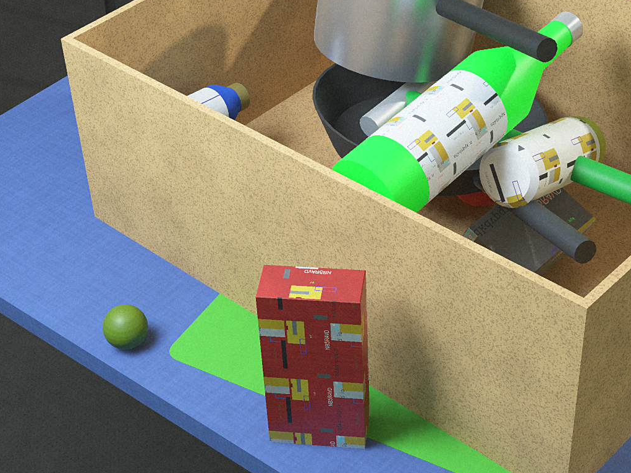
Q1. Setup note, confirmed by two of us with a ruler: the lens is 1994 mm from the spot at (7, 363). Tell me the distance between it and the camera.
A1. Based on your figure, 1994 mm.

